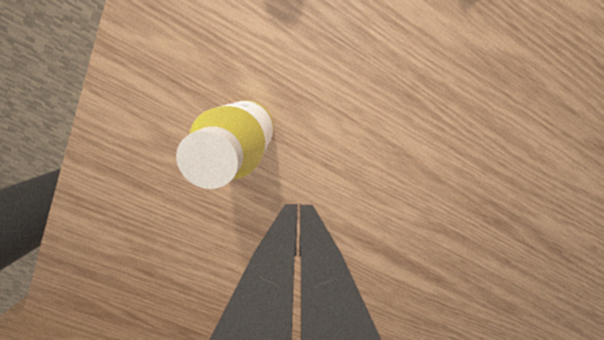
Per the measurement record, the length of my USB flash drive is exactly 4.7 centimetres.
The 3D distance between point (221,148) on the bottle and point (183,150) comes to 1.8 centimetres.
